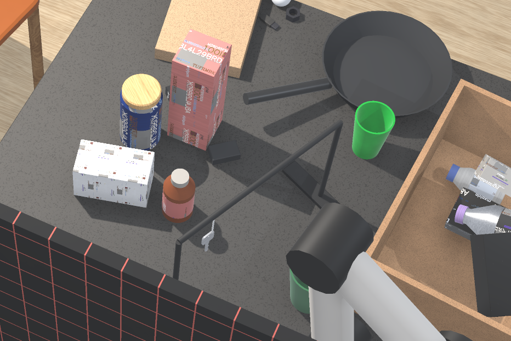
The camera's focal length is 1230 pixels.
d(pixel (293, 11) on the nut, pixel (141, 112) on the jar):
0.45 m.
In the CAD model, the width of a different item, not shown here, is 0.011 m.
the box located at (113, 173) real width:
0.13 m.
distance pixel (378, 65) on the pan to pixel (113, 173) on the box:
0.57 m.
